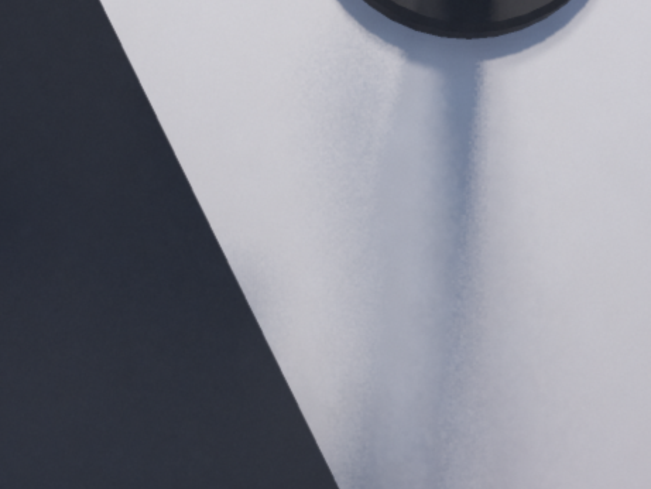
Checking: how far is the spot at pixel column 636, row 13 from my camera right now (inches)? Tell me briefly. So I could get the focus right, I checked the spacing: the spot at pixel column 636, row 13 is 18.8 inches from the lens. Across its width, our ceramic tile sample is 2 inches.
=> Measured from the camera, the spot at pixel column 636, row 13 is 18.8 inches away.
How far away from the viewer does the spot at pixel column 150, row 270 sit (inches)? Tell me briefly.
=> The distance between the lens and the spot at pixel column 150, row 270 is 11.4 inches.
